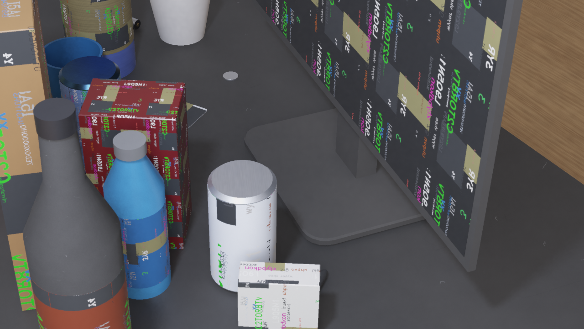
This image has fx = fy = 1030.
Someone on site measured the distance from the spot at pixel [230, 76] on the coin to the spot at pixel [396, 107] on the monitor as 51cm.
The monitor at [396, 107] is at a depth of 129.8cm.
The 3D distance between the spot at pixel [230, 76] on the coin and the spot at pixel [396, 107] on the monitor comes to 51cm.
